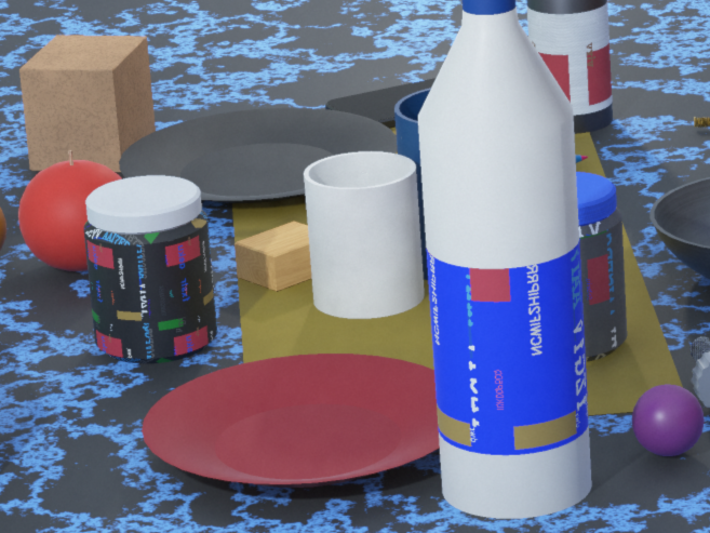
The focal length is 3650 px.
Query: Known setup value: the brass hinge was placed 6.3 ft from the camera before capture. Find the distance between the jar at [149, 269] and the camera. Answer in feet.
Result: 7.7 ft
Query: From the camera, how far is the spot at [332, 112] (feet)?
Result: 9.1 ft
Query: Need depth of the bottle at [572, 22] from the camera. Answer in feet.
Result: 8.9 ft
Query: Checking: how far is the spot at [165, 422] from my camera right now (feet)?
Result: 7.3 ft
